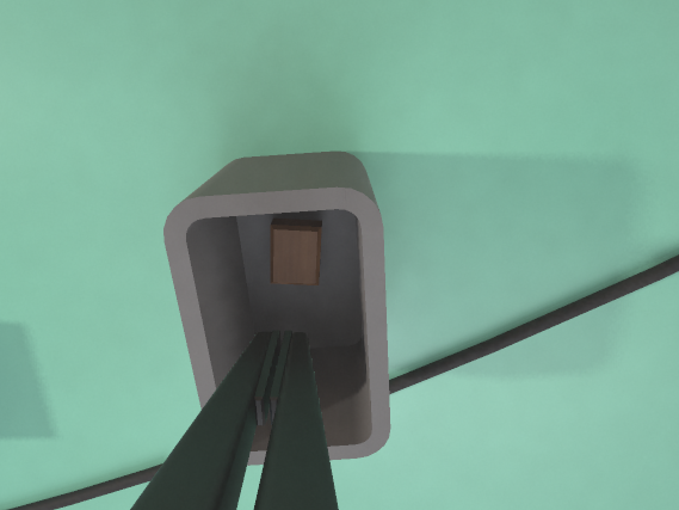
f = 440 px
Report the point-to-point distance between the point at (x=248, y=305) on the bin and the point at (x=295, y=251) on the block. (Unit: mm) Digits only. 37
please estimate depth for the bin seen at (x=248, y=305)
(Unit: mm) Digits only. 192
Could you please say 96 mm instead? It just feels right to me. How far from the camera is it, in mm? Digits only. 192
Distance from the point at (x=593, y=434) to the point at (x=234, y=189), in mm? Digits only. 222
